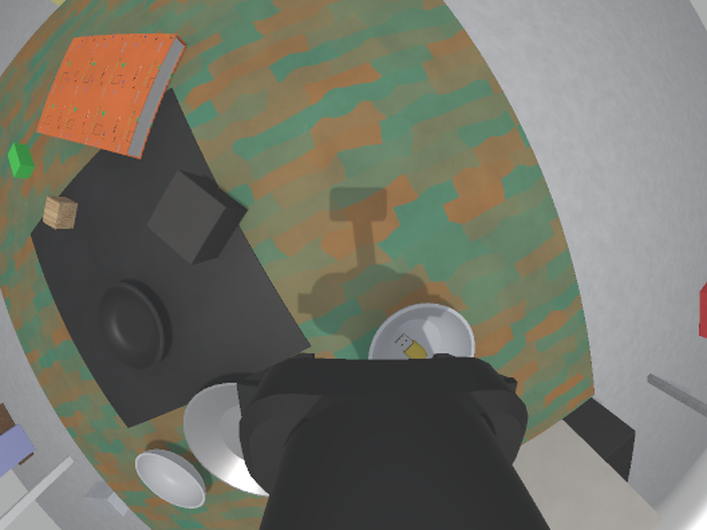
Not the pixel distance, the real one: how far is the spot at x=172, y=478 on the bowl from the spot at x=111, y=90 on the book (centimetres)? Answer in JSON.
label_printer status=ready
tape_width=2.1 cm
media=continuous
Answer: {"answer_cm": 48}
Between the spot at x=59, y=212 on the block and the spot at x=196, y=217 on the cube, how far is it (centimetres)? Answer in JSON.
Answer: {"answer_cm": 20.6}
